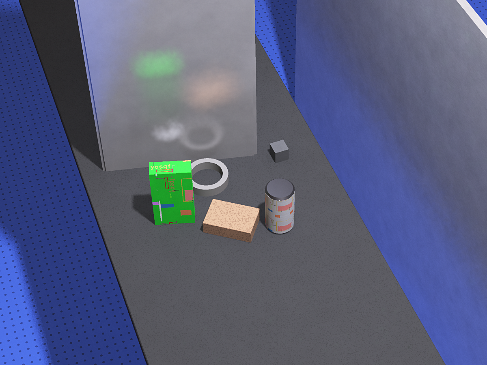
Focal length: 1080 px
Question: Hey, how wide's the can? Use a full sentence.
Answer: Width-wise, the can comes in at 0.06 m.

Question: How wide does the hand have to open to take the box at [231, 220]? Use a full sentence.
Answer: The box at [231, 220] measures 0.08 m across.

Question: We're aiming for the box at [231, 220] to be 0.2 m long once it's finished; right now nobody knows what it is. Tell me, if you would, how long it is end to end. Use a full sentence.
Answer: The overall length of the box at [231, 220] works out to 0.12 m.

